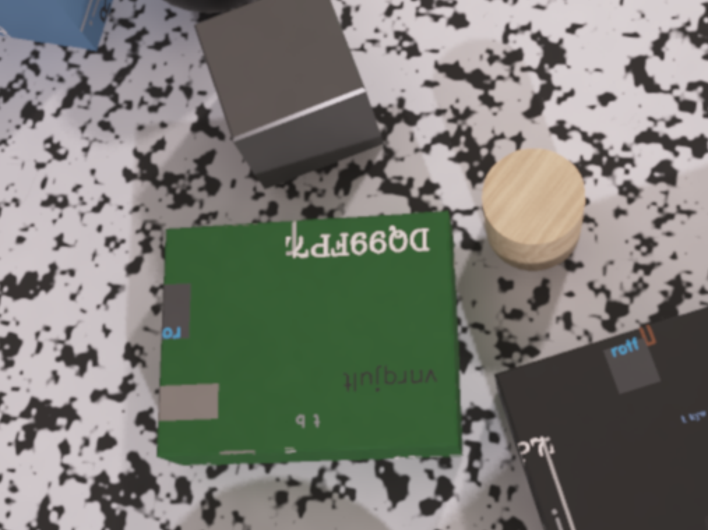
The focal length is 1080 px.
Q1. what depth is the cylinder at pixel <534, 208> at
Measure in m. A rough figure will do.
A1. 0.32 m

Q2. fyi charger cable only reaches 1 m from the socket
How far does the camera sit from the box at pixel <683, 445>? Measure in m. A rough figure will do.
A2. 0.3 m

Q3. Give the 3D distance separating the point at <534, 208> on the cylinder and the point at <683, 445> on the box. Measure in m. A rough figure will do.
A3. 0.08 m

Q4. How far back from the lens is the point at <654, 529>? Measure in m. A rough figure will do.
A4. 0.29 m

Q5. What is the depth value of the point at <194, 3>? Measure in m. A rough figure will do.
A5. 0.36 m

